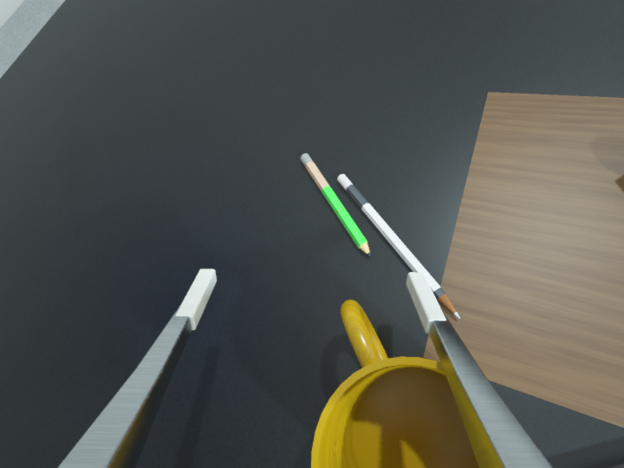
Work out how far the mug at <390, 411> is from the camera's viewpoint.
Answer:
194 millimetres from the camera.
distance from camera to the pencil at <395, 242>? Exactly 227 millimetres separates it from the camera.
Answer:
227 millimetres from the camera.
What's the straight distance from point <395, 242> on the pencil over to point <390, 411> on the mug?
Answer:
Straight line: 104 millimetres.
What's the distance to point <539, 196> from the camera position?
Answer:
217 millimetres from the camera.
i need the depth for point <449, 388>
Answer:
189 millimetres.
